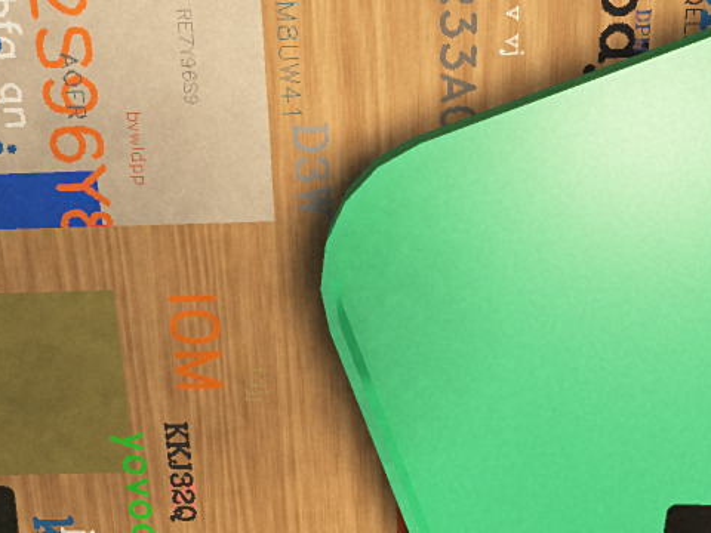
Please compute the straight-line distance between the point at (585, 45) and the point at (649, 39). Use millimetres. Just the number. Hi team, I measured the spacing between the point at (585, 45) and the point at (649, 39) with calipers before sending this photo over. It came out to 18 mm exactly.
18
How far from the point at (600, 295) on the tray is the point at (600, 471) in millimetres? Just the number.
61
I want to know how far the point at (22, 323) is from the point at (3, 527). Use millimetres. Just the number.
127
